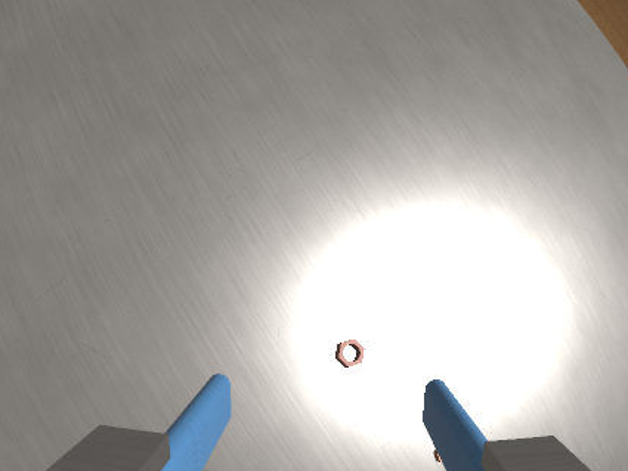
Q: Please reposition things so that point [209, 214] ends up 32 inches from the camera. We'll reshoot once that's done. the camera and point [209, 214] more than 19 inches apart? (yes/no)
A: no
